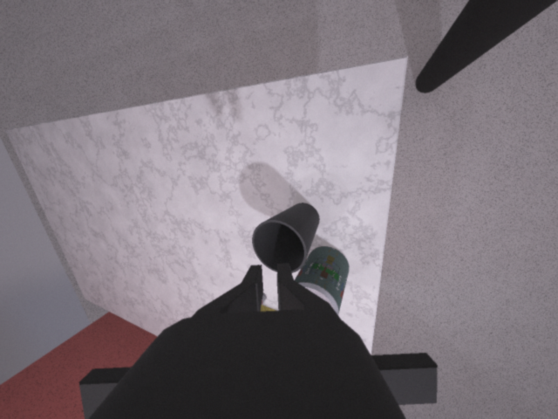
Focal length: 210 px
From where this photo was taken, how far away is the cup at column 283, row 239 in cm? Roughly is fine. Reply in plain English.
34 centimetres.
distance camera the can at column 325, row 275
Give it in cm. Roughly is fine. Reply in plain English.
Around 29 centimetres.
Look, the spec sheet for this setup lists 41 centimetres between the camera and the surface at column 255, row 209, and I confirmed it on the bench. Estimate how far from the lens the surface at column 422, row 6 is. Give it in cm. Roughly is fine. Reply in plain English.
The camera is 79 centimetres from the surface at column 422, row 6.
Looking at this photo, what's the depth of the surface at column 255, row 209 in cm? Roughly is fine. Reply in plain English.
The depth is 41 centimetres.
